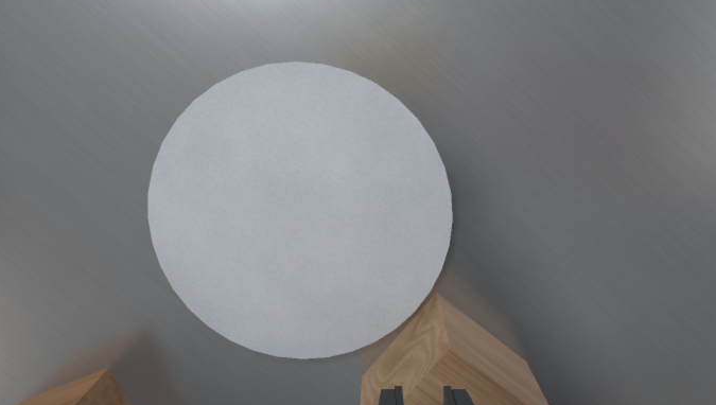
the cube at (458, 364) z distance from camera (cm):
14
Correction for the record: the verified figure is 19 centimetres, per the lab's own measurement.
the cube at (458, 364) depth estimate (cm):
19
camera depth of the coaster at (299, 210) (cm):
23
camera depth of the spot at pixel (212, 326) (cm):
24
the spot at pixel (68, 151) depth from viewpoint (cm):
23
